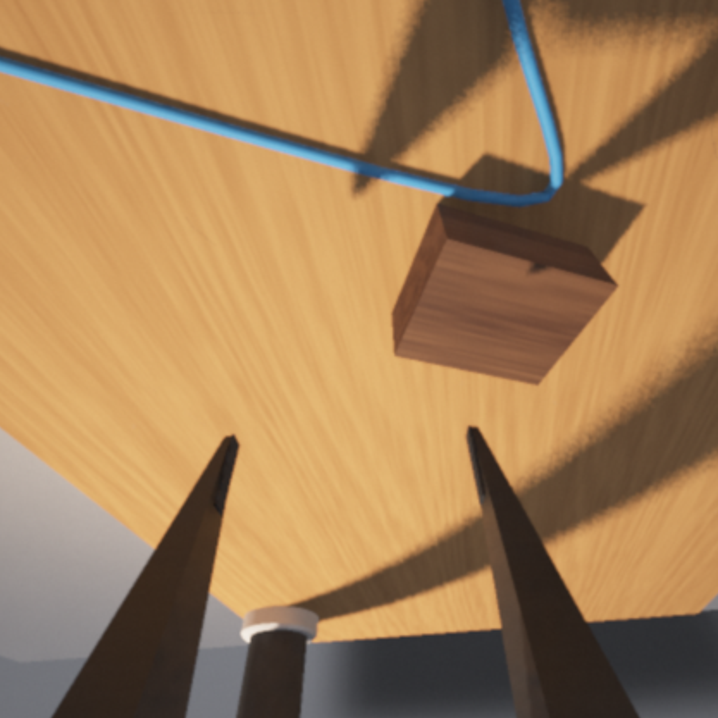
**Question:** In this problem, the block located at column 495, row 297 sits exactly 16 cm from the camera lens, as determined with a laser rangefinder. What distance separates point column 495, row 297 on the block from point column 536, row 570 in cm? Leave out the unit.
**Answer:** 9.6

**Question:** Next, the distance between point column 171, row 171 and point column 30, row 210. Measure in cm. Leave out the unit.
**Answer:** 6.3

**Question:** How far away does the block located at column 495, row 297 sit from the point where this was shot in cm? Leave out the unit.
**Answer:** 16

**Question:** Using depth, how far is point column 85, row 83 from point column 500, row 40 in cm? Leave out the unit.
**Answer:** 13.6

